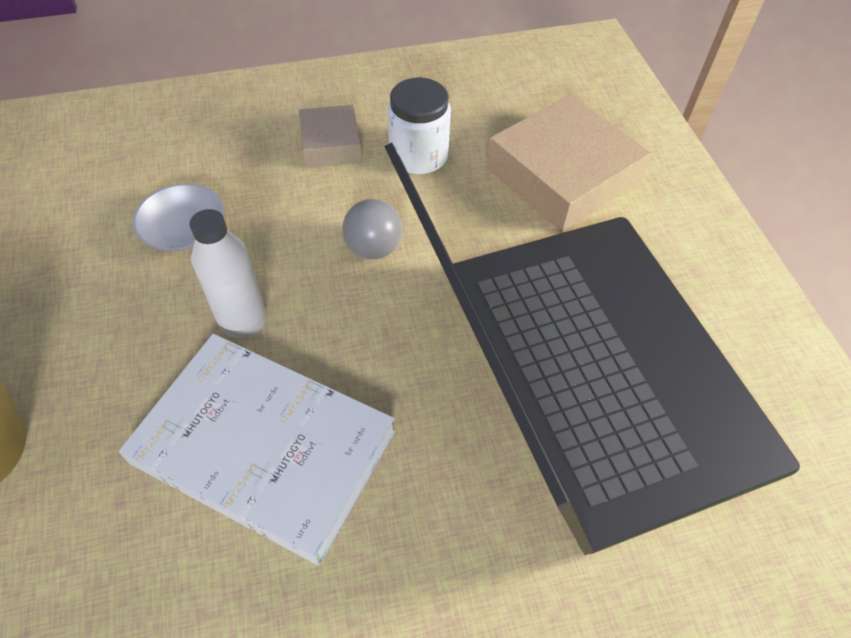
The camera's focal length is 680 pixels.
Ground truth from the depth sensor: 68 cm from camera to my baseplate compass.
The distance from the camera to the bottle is 62 cm.
